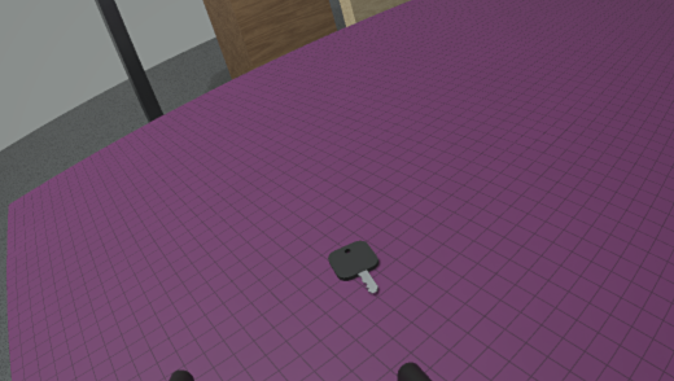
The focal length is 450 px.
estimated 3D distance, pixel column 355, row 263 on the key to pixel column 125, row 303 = 15.9 cm.
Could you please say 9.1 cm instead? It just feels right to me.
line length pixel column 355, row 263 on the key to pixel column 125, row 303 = 15.9 cm.
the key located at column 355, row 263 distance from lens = 26.1 cm.
